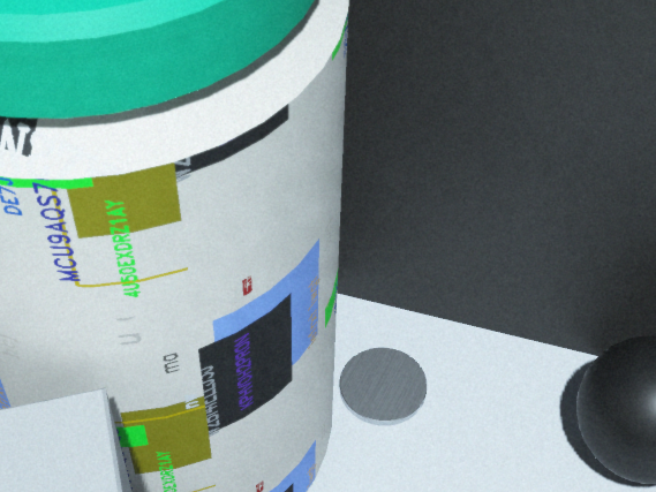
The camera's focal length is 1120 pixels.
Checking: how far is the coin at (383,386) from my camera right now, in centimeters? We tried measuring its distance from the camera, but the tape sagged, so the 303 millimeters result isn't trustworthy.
24.7cm
